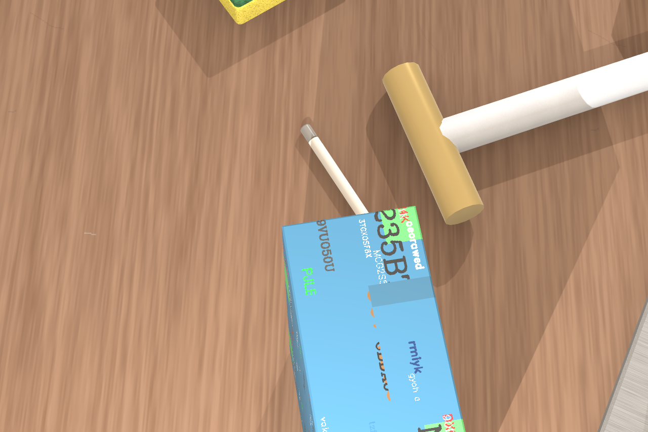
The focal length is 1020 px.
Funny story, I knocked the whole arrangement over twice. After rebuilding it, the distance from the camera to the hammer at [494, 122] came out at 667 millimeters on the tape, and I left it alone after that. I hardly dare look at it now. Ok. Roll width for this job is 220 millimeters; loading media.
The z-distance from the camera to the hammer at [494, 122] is 667 millimeters.
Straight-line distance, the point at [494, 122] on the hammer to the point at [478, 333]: 138 millimeters.
